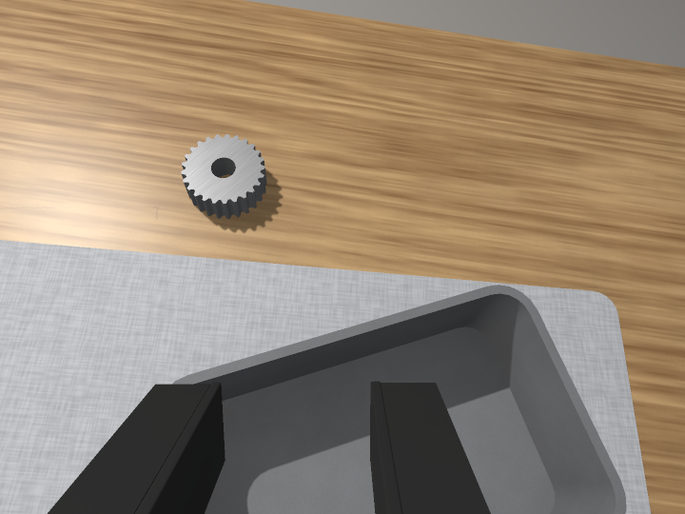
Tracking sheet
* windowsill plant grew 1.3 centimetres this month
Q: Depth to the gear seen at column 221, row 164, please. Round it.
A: Roughly 31 centimetres
